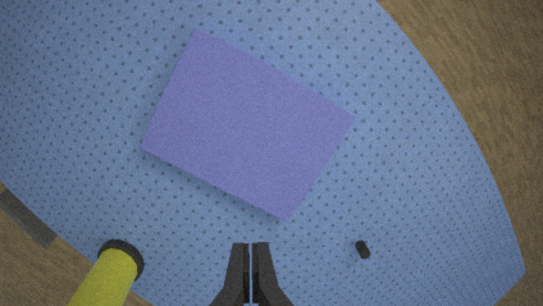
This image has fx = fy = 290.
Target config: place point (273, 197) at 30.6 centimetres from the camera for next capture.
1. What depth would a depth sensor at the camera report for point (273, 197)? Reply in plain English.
Roughly 40.9 centimetres from the viewpoint.
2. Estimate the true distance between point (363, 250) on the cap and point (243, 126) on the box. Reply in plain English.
Approximately 28.2 centimetres.
